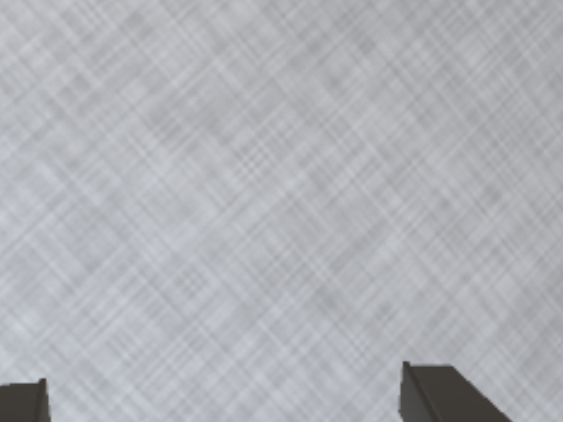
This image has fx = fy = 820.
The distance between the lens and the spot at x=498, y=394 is 8.6in.
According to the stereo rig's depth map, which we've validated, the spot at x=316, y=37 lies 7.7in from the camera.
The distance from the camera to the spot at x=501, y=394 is 8.7in.
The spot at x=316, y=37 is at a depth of 7.7in.
